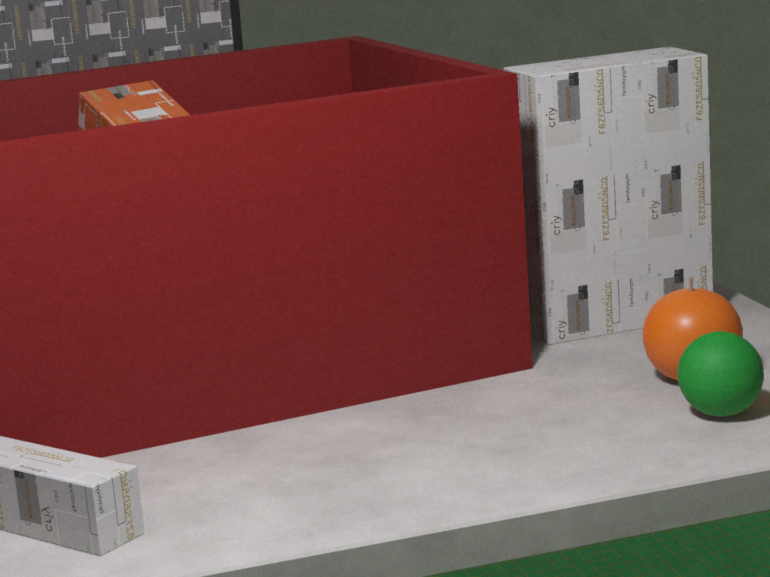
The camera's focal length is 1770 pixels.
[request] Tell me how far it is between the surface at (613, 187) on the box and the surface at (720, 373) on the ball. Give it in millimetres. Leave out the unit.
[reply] 241
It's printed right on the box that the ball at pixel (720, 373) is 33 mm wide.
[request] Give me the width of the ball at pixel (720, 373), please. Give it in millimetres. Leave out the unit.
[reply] 33
